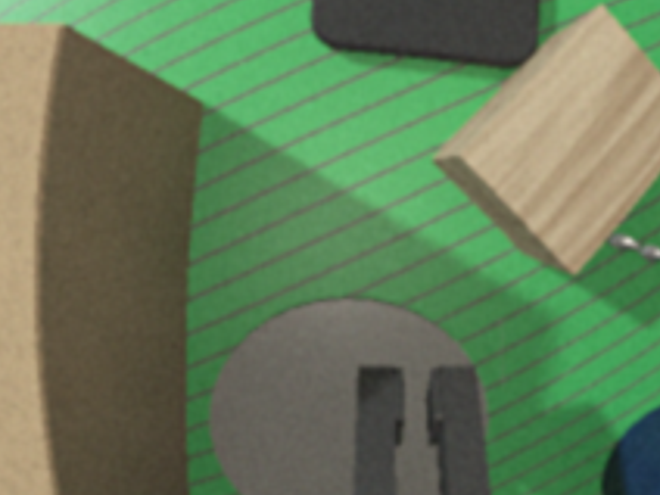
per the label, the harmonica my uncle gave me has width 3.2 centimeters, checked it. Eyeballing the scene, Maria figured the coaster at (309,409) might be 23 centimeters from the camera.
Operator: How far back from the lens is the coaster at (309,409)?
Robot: The coaster at (309,409) is at a depth of 17 centimeters.
